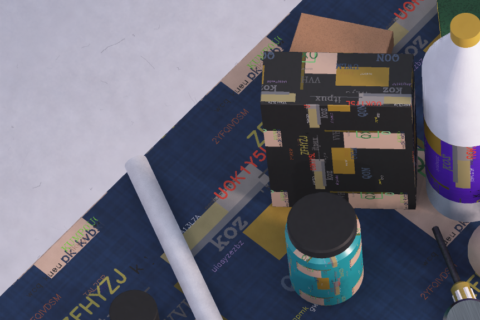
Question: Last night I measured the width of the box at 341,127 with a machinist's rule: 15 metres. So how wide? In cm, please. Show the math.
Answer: 15 metres can't be right, so I'll go by the picture.
Depth ≈ 332.1 cm
Edges: (263, 129), (416, 131)
Apparent span = √((416 − 263)² + (131 − 129)²) = 153 px
Focal length ≈ 3320 px
Real span = depth × apparent span / focal length = 332.1 × 153 / 3320 = 15.3 cm
